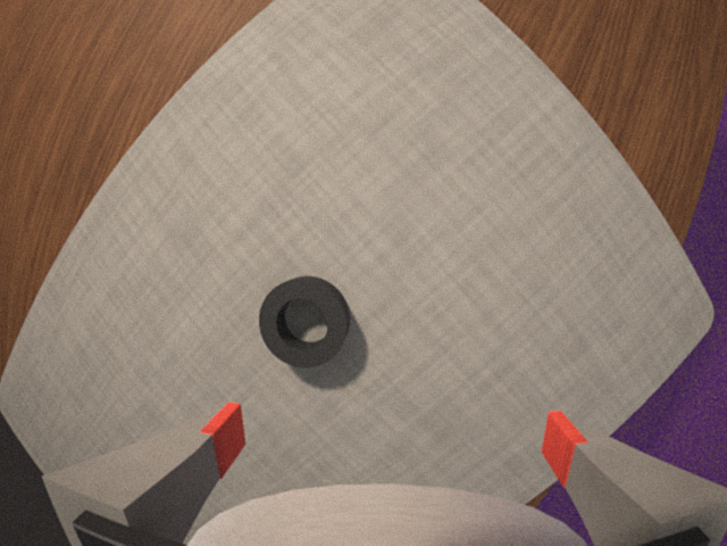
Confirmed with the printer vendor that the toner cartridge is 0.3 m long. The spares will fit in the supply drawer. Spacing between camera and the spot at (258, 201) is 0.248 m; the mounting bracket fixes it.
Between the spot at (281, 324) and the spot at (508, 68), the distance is 0.224 m.
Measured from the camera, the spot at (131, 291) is 0.265 m away.
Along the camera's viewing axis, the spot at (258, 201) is 0.248 m out.
